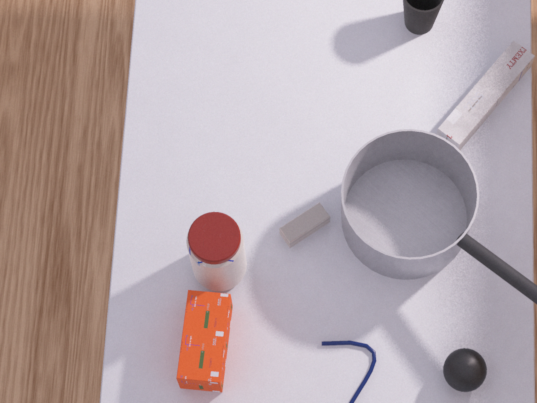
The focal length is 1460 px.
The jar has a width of 0.08 meters.
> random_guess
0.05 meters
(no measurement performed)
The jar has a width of 0.08 meters.
